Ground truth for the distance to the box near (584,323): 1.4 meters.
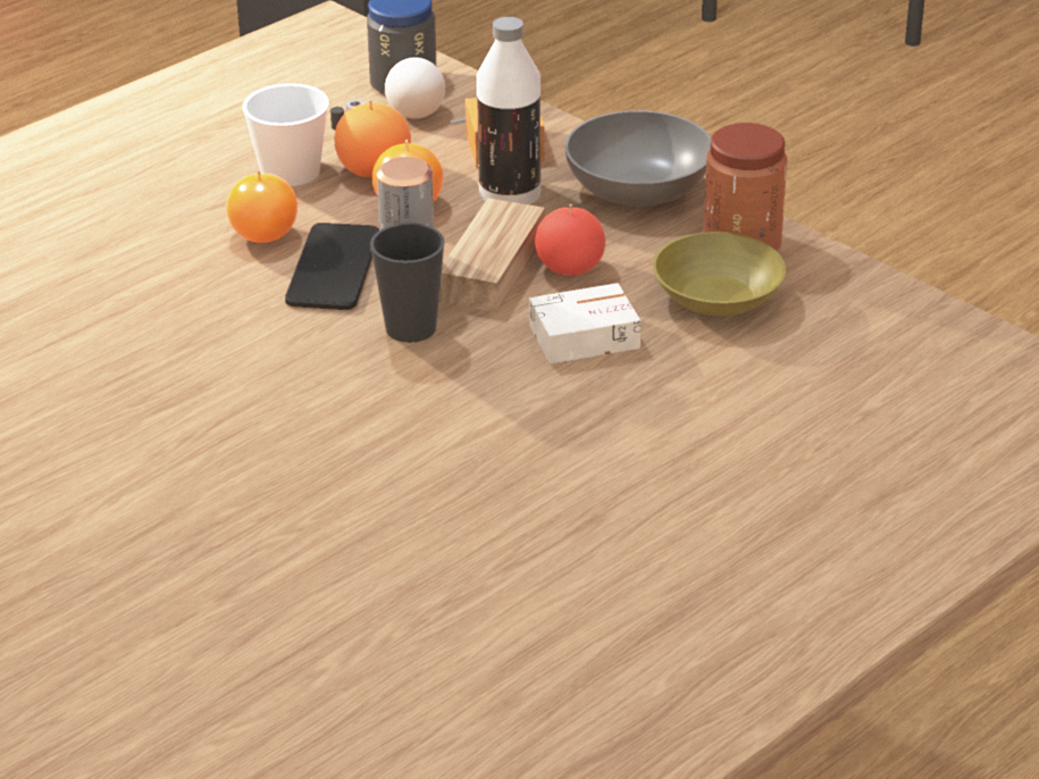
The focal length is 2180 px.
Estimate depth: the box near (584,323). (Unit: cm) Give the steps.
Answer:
Depth = 140.0 cm (given)
Answer: 140.0 cm
